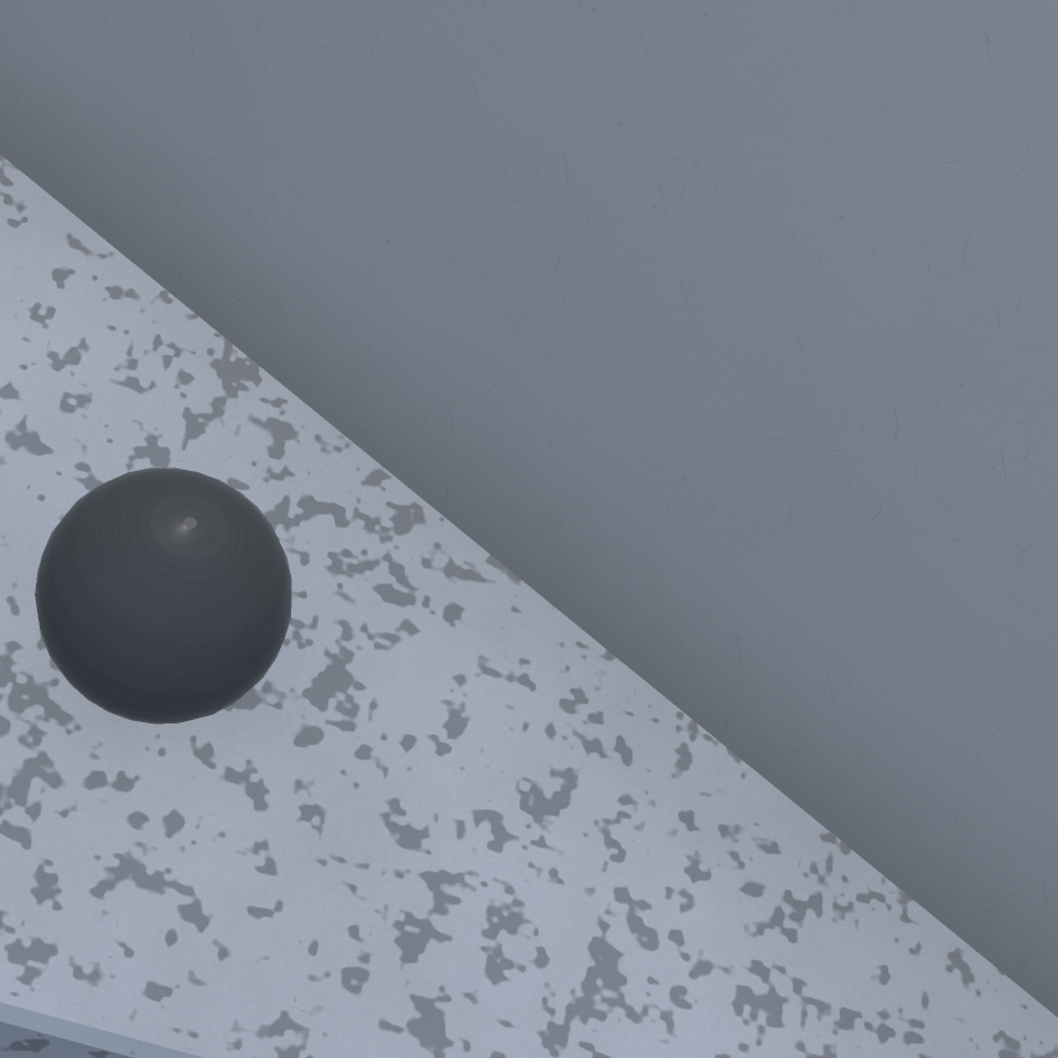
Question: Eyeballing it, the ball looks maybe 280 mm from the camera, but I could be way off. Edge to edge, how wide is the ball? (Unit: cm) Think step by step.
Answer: Depth ≈ 39.6 cm
Endpoints: (48, 653), (277, 539)
Apparent size = √((277 − 48)² + (653 − 539)²) = 256 px
Focal length ≈ 2600 px
Real size = depth × apparent size / focal length = 39.6 × 256 / 2600 = 3.9 cm
